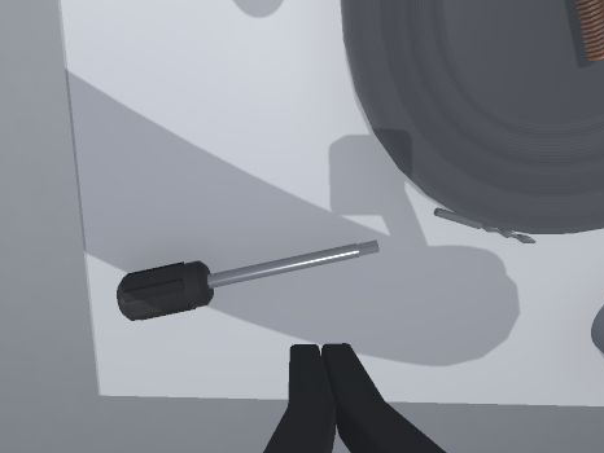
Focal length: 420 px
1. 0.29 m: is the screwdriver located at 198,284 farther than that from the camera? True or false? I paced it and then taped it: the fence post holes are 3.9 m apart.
False
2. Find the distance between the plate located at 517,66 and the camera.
Approximately 0.188 m
